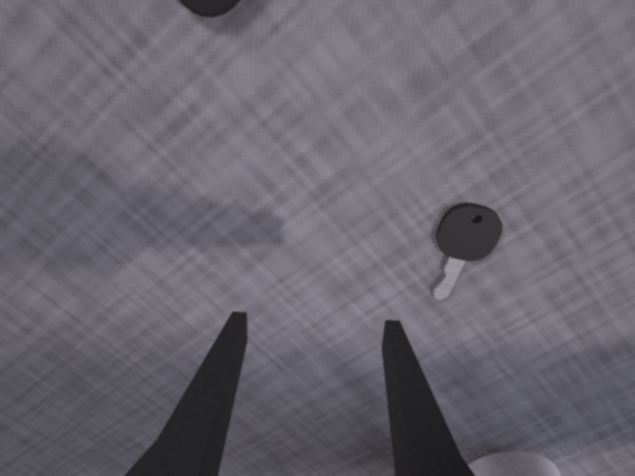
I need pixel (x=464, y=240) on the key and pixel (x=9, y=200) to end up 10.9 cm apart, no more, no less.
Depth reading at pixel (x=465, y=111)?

~17.1 cm.

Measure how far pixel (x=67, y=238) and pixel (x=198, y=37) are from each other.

~10.2 cm.

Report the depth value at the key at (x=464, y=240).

~19.2 cm.

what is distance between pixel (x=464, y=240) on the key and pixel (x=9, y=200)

~18.3 cm.

